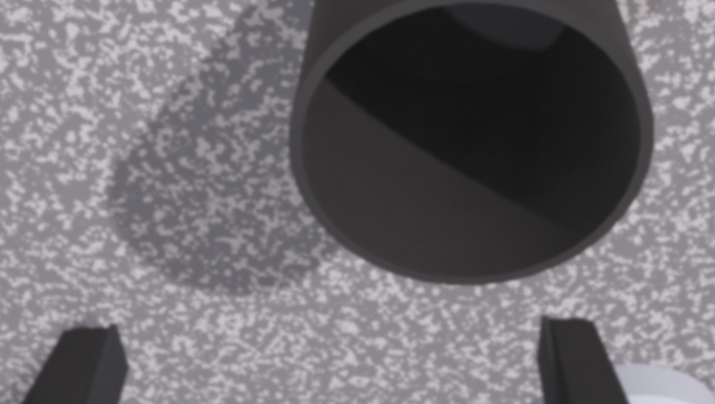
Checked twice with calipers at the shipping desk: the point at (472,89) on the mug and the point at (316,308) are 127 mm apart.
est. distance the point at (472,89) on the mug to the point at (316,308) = 127 mm.
